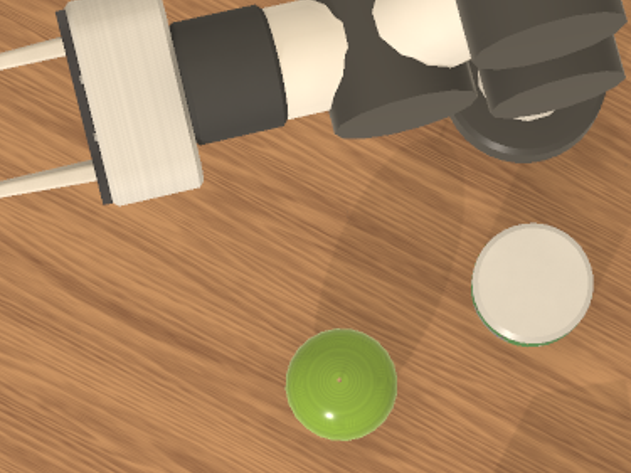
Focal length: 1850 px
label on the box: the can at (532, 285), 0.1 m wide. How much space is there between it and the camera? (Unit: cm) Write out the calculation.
Physical size ≈ 10.0 cm (your figure)
Opposite edges: (471, 285), (593, 285)
Size in the image = 593 − 471 = 122 px
Depth = focal length × physical size / size in the image = 1850 × 10.0 / 122 = 151.6 cm
